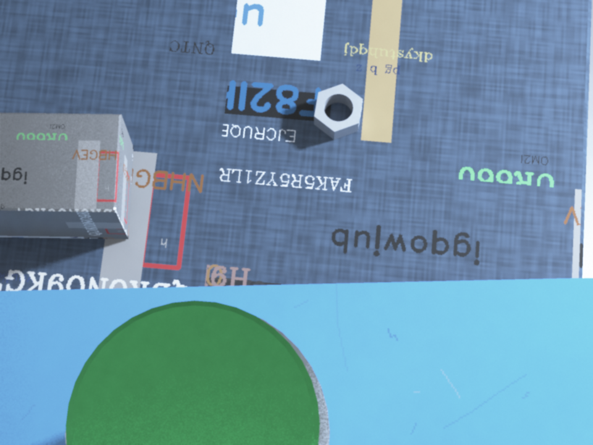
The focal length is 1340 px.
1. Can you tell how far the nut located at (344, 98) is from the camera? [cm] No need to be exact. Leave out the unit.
58
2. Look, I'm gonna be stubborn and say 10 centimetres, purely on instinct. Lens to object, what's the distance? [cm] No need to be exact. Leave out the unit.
58
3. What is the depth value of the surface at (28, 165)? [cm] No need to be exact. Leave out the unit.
53
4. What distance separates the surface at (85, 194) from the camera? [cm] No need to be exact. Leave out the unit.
53
